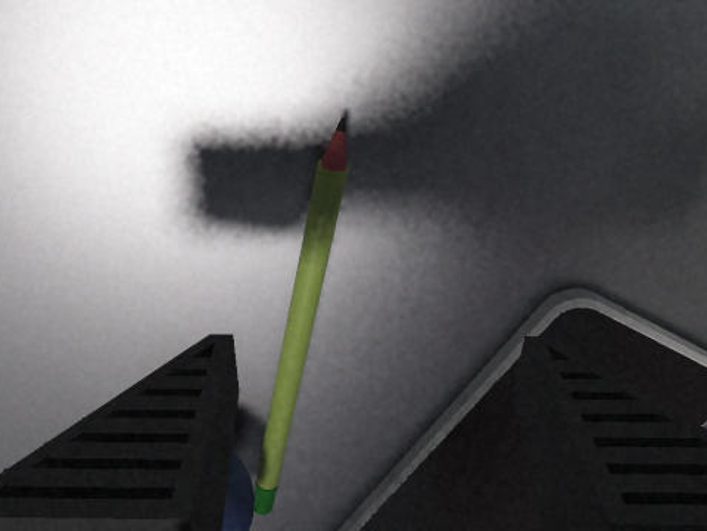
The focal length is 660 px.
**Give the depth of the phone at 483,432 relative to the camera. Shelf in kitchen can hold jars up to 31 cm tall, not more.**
21.6 cm

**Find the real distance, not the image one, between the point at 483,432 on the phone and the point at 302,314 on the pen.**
7.5 cm

